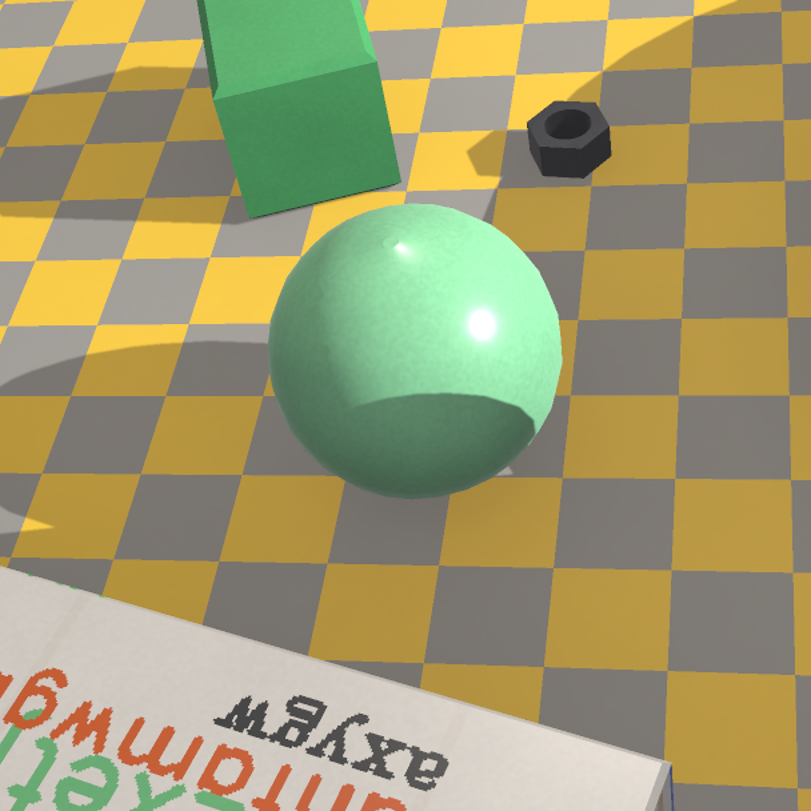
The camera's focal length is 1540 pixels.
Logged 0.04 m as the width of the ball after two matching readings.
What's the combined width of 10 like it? 0.4 m
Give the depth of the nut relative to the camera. 0.269 m
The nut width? 0.014 m
